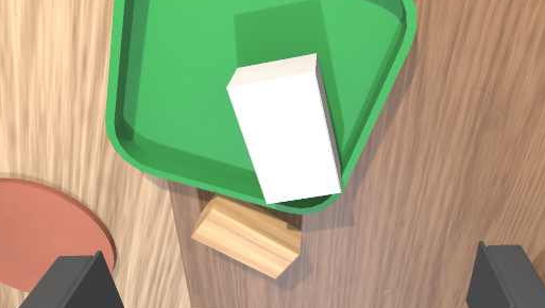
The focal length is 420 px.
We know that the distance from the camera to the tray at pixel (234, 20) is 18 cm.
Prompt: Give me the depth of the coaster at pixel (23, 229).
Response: around 25.5 cm

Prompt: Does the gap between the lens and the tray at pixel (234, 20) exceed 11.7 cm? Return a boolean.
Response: true

